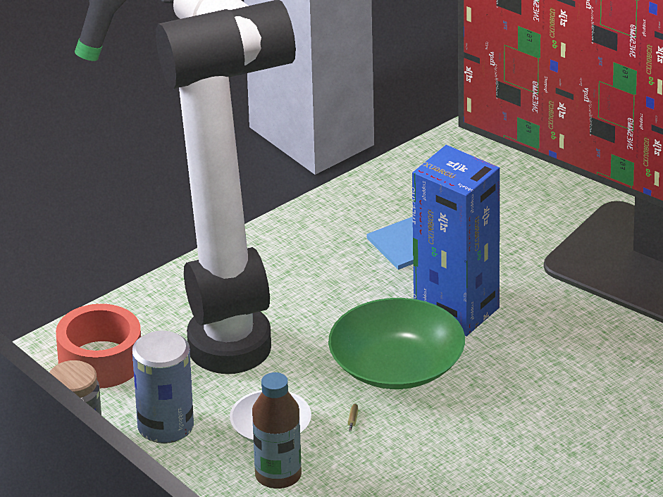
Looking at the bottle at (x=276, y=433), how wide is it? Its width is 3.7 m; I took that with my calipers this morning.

Roughly 0.05 m. The 3.7 m figure must have the wrong number or unit.

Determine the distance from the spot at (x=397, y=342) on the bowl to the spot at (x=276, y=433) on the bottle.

Approximately 0.3 m

